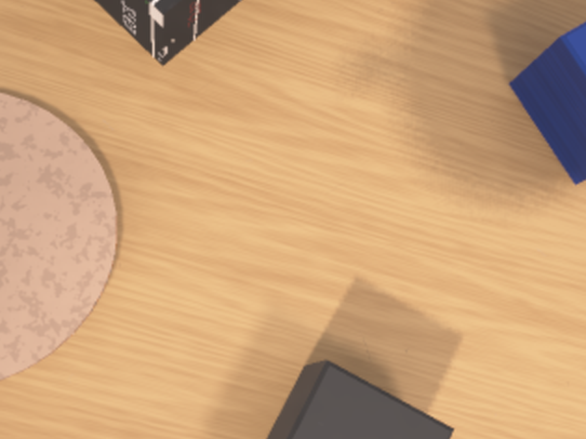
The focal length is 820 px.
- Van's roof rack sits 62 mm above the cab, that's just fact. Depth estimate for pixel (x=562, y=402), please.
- 281 mm
